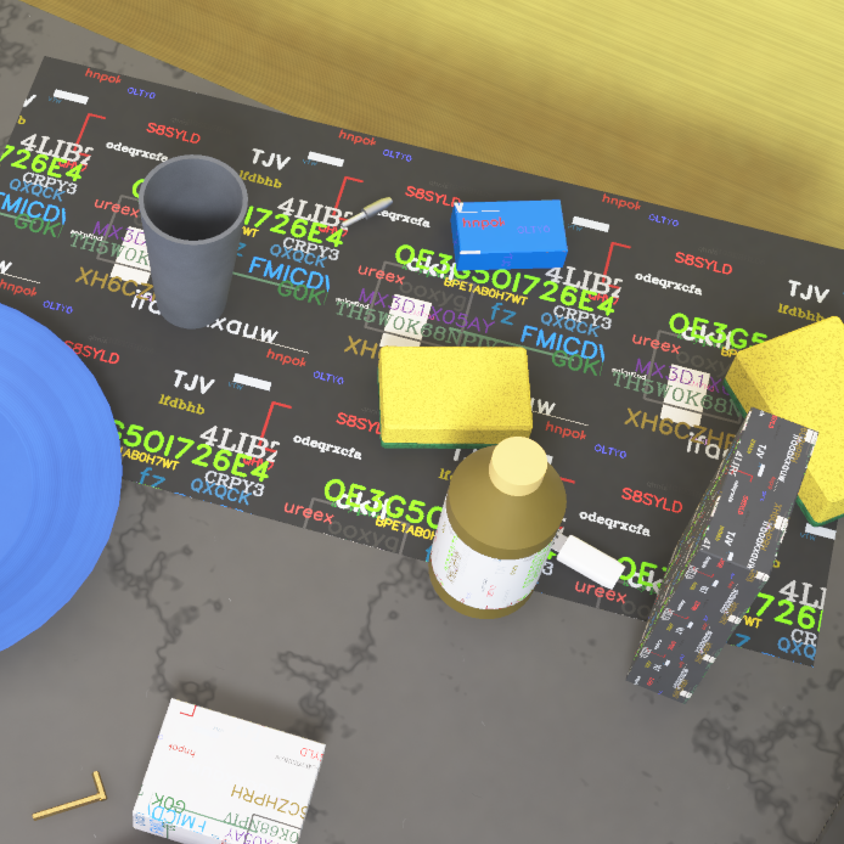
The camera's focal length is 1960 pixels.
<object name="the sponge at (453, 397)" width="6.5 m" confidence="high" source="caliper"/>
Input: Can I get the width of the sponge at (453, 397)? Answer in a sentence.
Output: That 6.5 m doesn't fit this picture. I'd estimate 6.5 cm.
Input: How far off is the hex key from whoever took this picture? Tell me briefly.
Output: Roughly 112.3 cm from the viewpoint.
